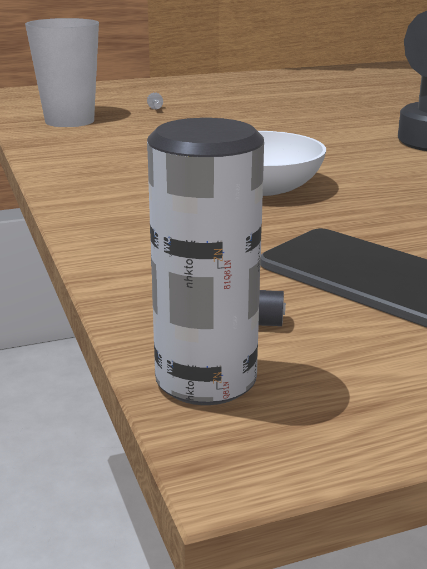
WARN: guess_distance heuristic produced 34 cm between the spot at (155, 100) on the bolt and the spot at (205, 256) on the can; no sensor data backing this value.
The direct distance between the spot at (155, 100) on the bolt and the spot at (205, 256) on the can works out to 63 cm.
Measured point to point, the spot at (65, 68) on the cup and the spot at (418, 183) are 40 cm apart.
